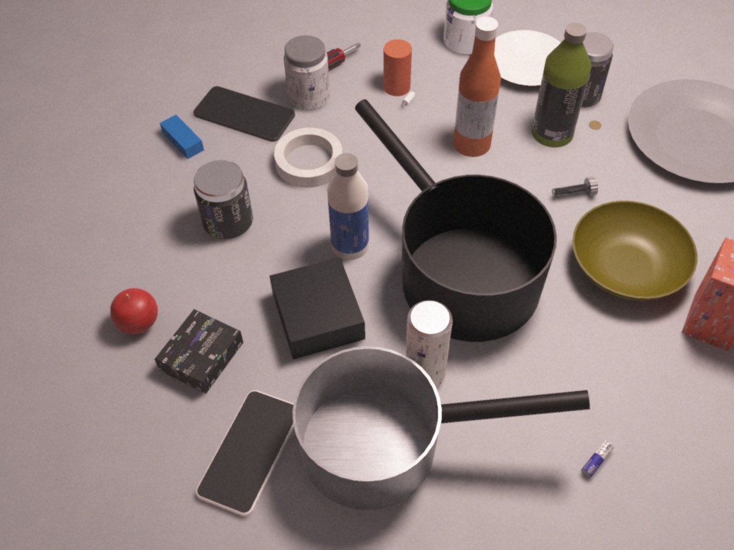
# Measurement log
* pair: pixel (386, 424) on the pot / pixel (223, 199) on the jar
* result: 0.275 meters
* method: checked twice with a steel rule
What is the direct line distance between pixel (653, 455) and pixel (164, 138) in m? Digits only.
0.627
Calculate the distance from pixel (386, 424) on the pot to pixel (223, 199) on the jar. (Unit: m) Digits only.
0.275
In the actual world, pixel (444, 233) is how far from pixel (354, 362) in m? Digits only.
0.208
